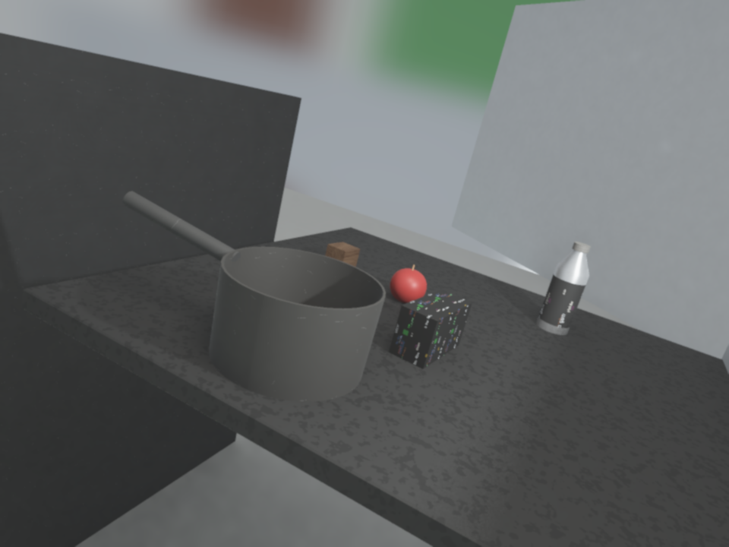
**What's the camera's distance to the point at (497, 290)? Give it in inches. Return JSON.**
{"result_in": 48.2}

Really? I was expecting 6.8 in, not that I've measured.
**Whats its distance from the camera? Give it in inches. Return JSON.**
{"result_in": 48.2}

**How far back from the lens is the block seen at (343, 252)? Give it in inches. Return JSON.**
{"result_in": 42.1}

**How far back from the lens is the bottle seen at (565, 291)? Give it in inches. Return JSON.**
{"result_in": 39.8}

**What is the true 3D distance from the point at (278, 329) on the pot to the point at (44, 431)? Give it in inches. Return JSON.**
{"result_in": 32.6}

